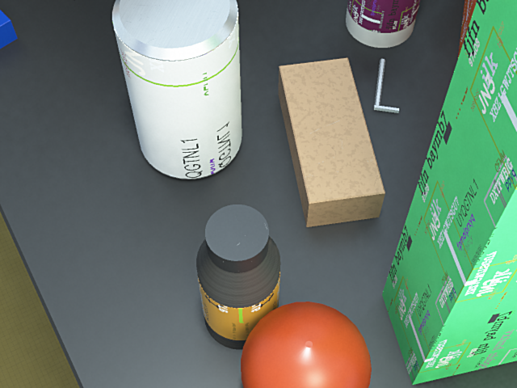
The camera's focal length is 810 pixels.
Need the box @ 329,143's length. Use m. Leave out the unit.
0.107
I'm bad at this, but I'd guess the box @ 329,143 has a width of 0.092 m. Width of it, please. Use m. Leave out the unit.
0.049
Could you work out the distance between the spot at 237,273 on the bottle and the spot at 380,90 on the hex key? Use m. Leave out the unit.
0.214
